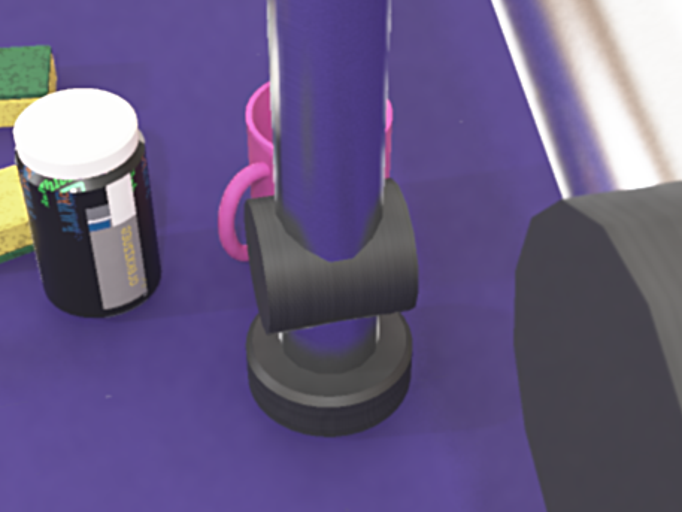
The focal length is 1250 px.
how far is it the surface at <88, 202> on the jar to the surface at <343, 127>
0.195 metres

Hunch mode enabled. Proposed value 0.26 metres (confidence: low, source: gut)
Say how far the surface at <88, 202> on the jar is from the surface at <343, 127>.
0.195 metres

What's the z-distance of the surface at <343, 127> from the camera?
0.589 metres

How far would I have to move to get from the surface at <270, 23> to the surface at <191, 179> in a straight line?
0.33 metres

